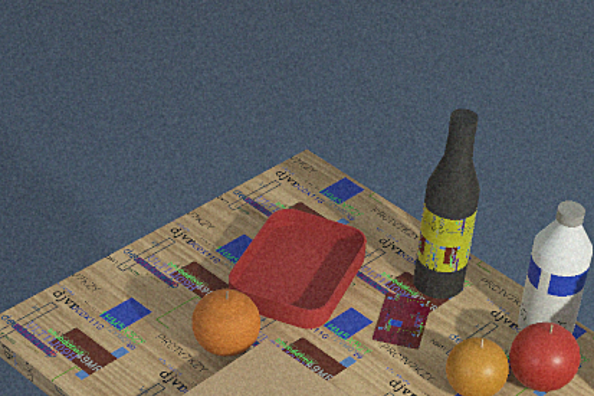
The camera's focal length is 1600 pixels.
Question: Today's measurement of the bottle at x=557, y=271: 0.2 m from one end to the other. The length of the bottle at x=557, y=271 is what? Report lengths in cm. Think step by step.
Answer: Physical span = 20.0 cm, as given
There's nothing to calculate: the length is 20.0 cm.
